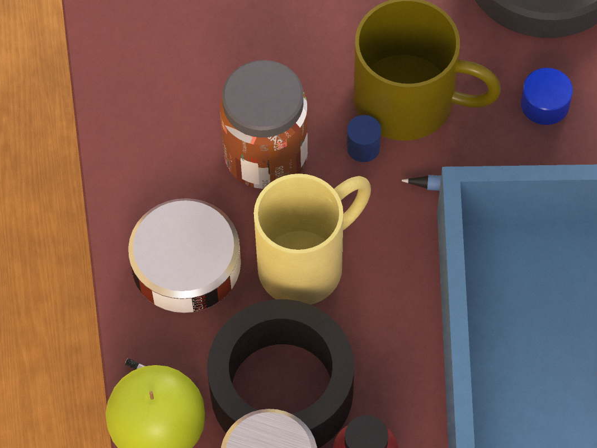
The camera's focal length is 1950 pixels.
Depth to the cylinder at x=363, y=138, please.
about 1.53 meters
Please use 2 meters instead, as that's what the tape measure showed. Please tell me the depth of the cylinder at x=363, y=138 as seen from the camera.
2 meters
